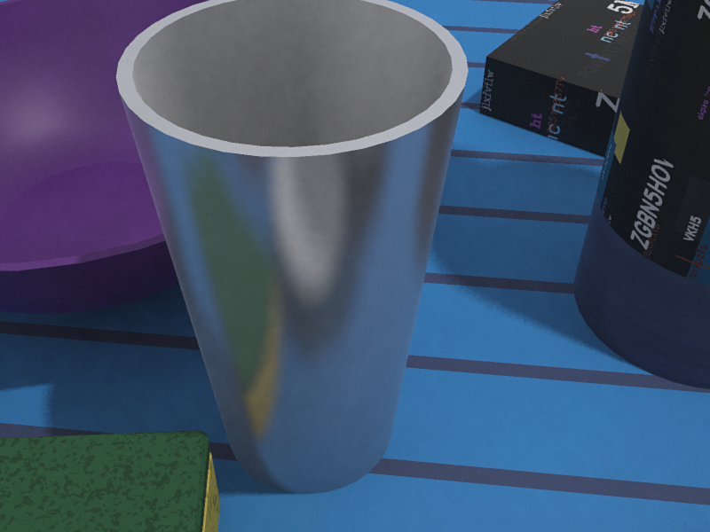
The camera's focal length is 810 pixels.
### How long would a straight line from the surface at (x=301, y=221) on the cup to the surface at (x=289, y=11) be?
2.5 inches

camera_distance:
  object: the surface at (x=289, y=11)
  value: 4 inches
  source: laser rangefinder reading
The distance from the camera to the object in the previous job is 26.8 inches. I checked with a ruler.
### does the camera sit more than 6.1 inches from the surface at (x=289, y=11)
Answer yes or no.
no

